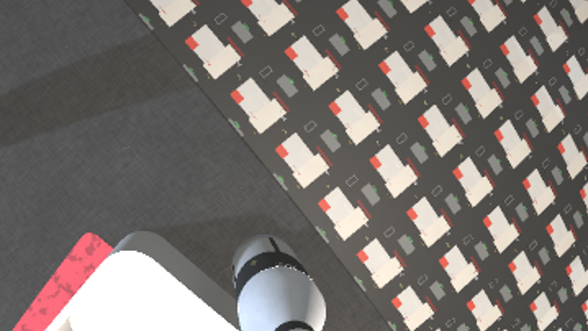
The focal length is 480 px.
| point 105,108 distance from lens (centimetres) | 42.5 |
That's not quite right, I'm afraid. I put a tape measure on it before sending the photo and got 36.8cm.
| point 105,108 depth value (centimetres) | 36.8 |
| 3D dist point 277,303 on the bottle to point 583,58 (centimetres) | 119.8 |
